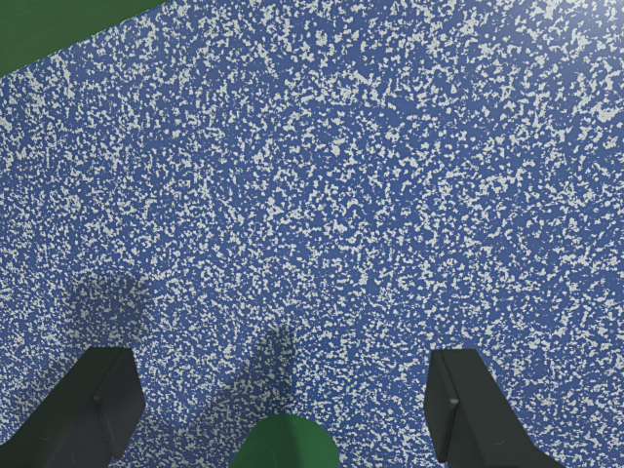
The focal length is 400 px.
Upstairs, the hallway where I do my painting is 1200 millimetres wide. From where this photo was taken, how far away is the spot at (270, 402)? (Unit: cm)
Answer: 24.7 centimeters
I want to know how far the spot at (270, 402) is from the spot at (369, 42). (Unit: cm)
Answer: 20.6 centimeters
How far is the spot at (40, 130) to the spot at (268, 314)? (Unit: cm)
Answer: 16.1 centimeters
